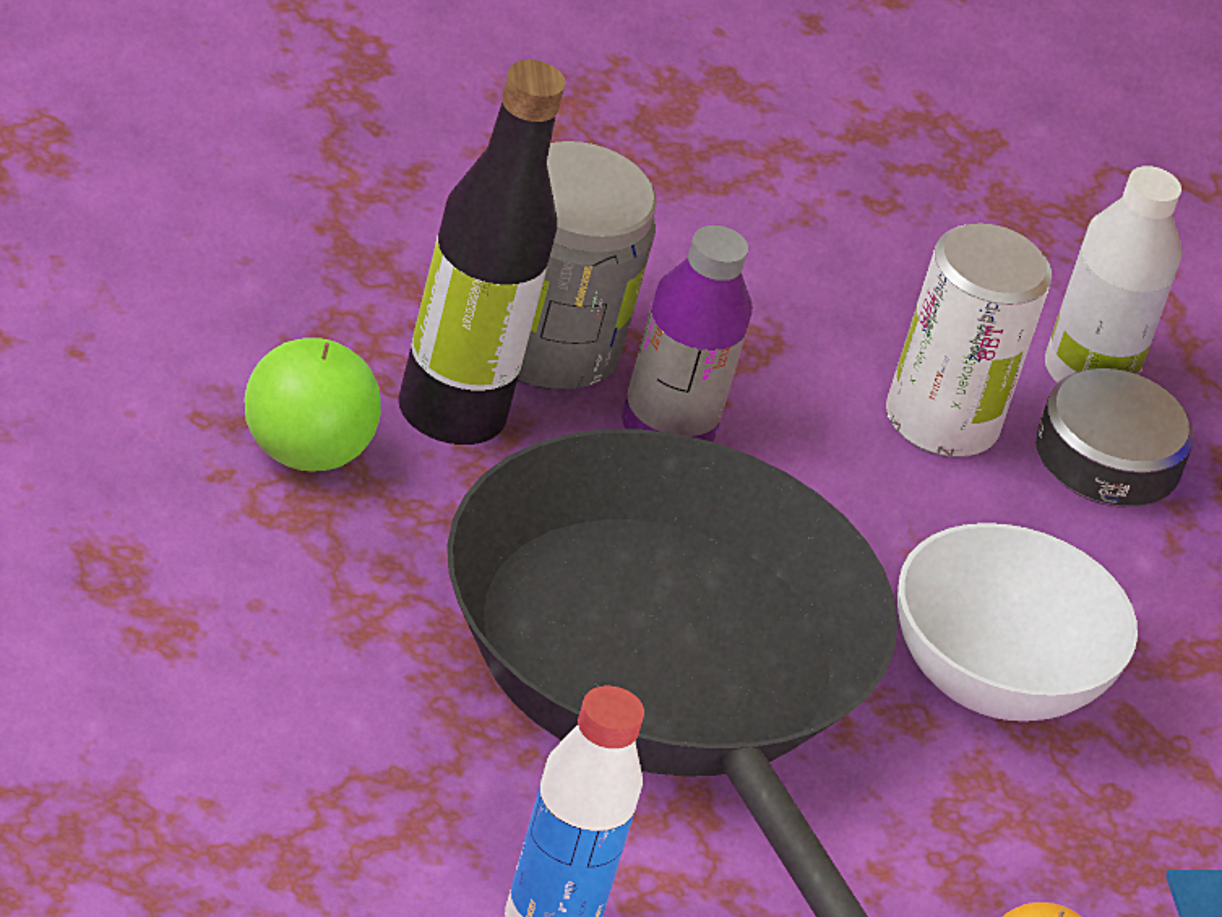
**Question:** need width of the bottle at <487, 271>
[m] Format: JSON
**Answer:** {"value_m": 0.06}

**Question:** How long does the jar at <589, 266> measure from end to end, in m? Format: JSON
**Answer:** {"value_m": 0.13}

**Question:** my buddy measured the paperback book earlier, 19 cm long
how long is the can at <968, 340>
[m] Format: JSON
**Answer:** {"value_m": 0.13}

